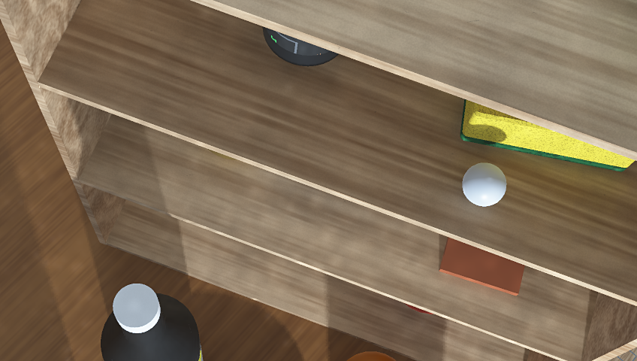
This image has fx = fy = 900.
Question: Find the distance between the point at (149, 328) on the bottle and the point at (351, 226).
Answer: It comes to 215 mm.

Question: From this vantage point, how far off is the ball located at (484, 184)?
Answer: It's roughly 566 mm from the lens.

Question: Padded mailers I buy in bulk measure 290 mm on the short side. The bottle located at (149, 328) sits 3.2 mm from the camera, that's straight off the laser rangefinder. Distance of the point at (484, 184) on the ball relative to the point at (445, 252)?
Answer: roughly 196 mm

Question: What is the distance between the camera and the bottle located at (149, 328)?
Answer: It looks closer to 612 mm, so I'd double-check that 3.2 mm.

